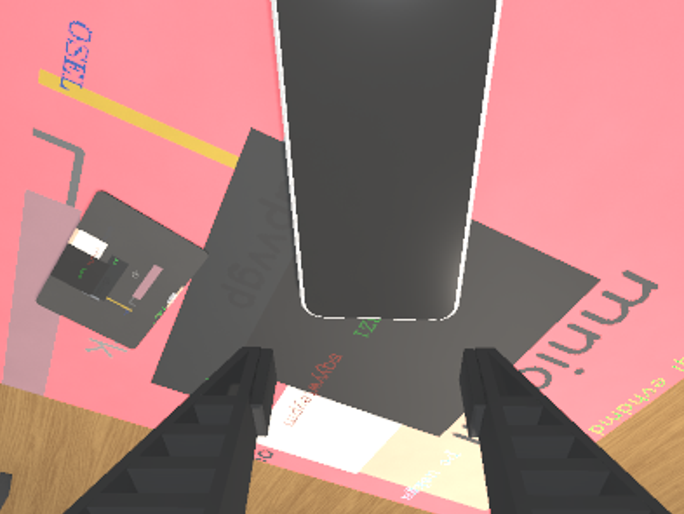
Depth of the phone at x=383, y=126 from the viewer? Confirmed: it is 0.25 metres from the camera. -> 0.25 metres
